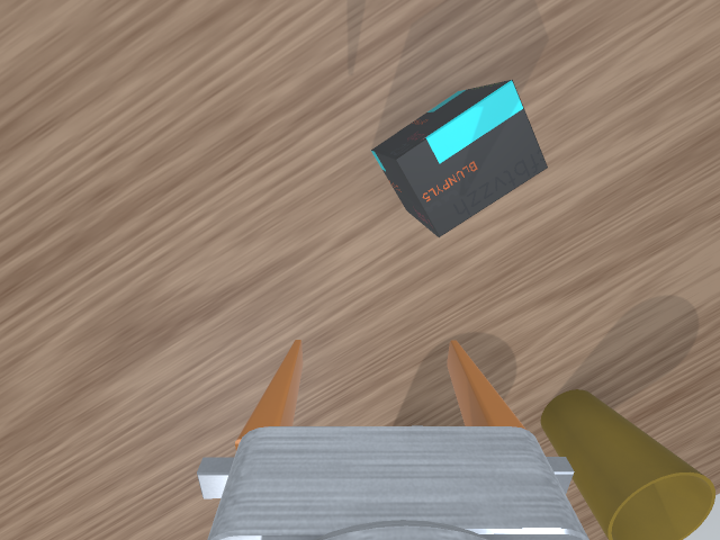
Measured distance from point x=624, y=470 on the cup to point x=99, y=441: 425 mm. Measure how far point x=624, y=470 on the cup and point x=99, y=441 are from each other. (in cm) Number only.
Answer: 42.5
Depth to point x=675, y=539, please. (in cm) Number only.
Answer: 30.5
